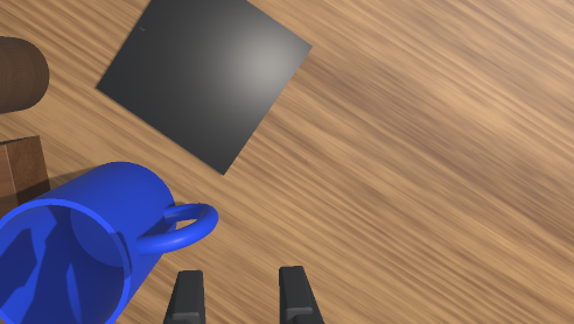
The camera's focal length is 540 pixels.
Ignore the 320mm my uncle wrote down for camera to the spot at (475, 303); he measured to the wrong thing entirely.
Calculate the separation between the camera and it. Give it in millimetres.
Around 366mm
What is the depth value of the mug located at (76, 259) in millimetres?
Around 346mm
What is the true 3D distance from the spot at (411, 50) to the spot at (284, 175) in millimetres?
Around 112mm
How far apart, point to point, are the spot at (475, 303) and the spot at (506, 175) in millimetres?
Around 86mm
